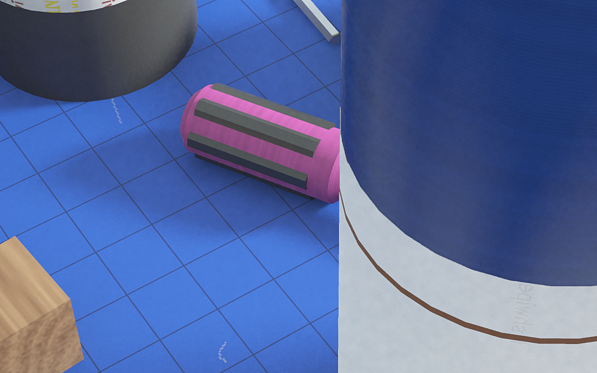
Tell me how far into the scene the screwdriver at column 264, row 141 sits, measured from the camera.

Depth: 0.433 metres.

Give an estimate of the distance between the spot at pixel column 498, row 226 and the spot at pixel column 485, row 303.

~0.021 metres

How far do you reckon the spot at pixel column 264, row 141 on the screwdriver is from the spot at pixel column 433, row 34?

0.226 metres or so.

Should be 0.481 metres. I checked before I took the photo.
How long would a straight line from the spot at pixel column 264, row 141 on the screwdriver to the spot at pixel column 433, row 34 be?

It comes to 0.481 metres.

